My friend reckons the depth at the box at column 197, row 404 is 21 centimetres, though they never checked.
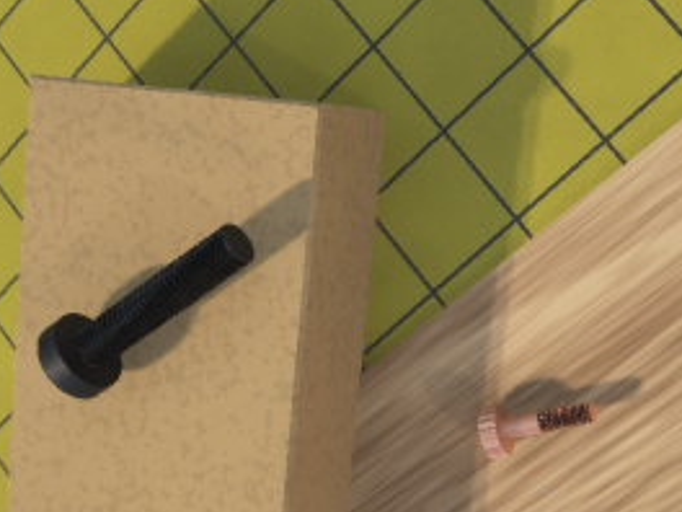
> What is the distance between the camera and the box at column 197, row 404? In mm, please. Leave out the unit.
193
